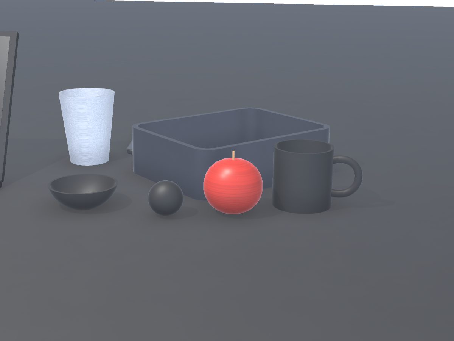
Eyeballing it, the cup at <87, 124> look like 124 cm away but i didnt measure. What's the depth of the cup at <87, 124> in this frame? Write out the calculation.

Real span ≈ 6.9 cm
Edge pixels: (64, 126), (111, 126)
Span in pixels = 111 − 64 = 47 px
Focal length ≈ 720 px
Depth = focal length × real span ÷ span in pixels = 720 × 6.9 ÷ 47 = 105.7 cm
